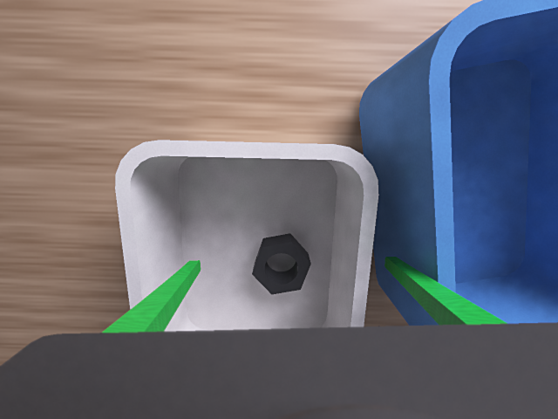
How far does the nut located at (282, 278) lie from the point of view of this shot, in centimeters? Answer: 19.6
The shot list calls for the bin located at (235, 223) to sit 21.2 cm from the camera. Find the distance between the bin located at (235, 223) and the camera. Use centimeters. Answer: 19.7
